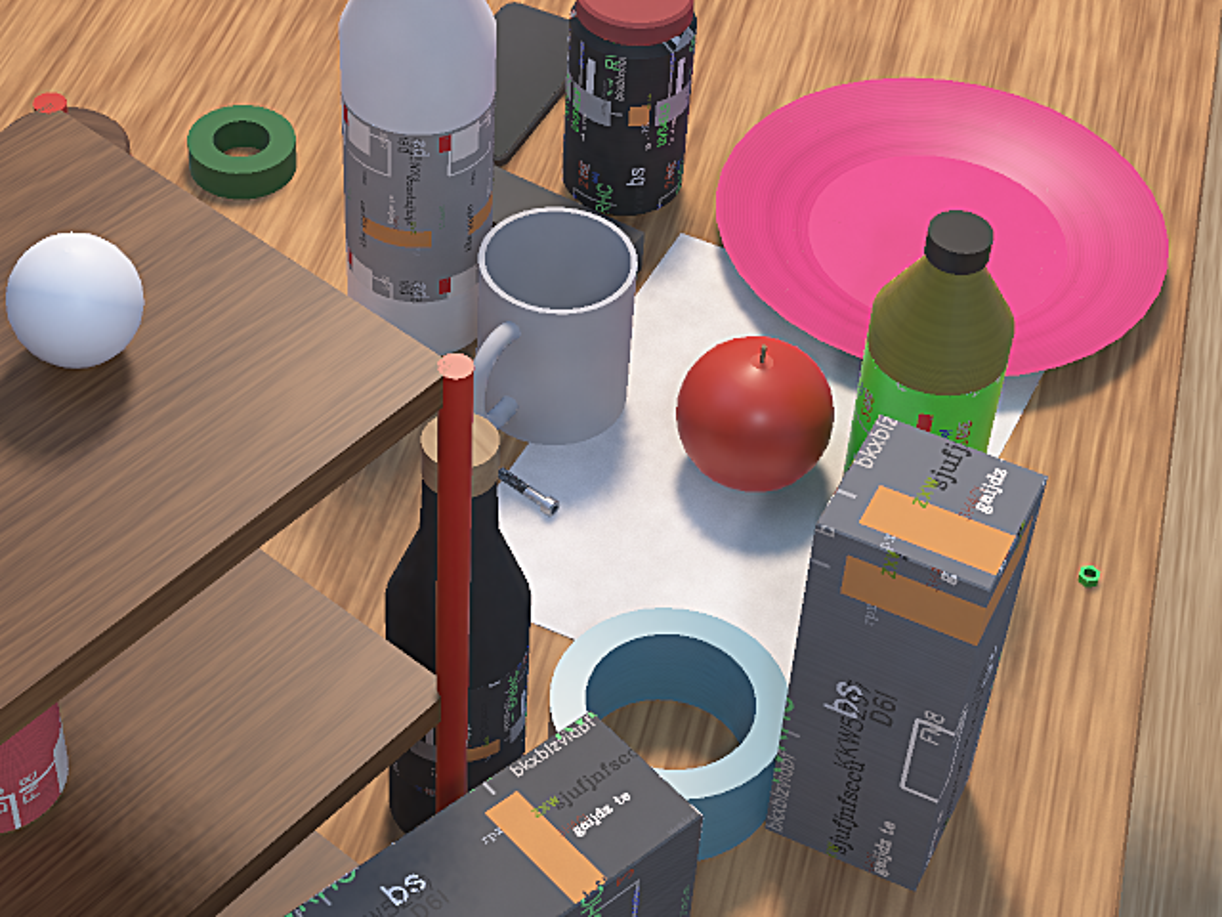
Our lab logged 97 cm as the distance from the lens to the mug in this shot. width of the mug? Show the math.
Distance = 97.0 cm (given)
Edge pixels: (478, 323), (630, 329)
Size in pixels = sqrt((630 - 478)^2 + (329 - 323)^2) = 152 px
Focal length ≈ 2490 px
Real size = distance * size in pixels / focal length = 97.0 * 152 / 2490 = 5.9 cm
